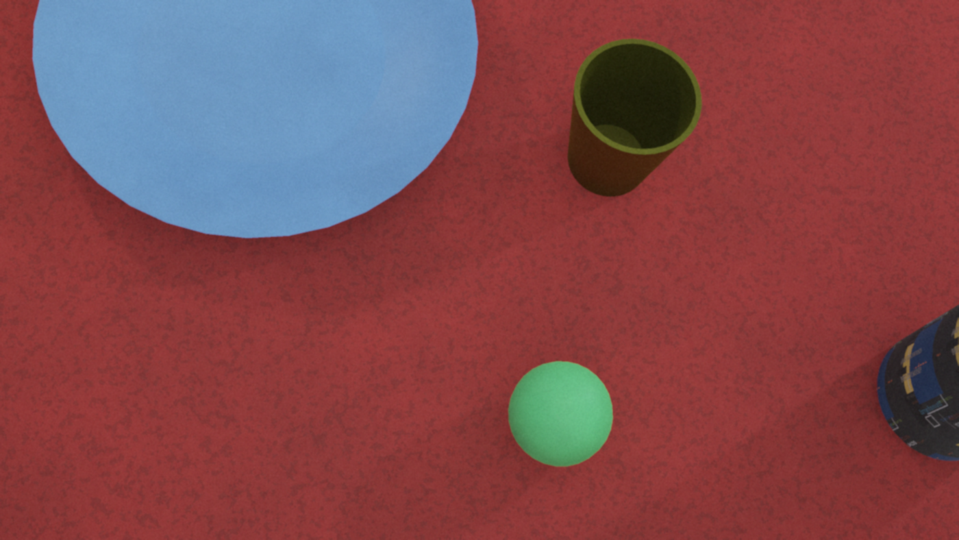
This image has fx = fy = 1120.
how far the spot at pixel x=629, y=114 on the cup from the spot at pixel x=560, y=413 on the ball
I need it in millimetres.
The Euclidean distance from the spot at pixel x=629, y=114 on the cup to the spot at pixel x=560, y=413 on the ball measures 192 mm.

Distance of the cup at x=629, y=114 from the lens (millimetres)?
The z-distance from the camera to the cup at x=629, y=114 is 645 mm.

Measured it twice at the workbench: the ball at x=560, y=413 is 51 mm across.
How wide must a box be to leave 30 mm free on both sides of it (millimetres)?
That would be 111 mm.

